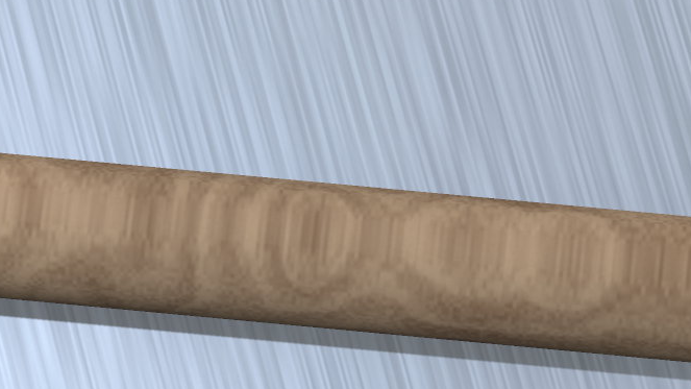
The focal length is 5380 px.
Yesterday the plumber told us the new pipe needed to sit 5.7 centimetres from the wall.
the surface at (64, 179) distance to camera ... 91.6 centimetres.
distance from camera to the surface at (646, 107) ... 94.3 centimetres.
